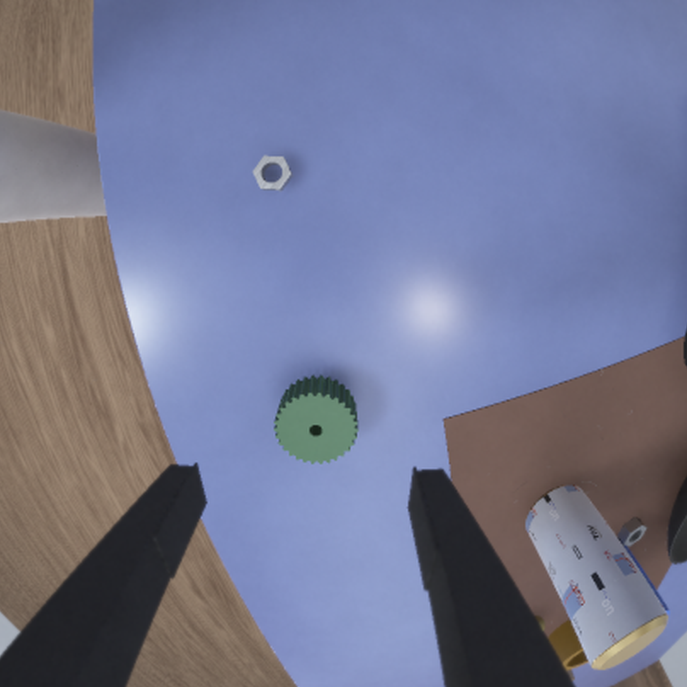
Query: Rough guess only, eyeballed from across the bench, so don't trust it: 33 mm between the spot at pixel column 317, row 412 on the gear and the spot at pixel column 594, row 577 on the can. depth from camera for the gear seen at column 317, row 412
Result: 180 mm.
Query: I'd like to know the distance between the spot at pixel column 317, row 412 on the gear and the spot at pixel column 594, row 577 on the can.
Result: 192 mm.
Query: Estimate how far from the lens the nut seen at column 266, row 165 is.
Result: 158 mm.
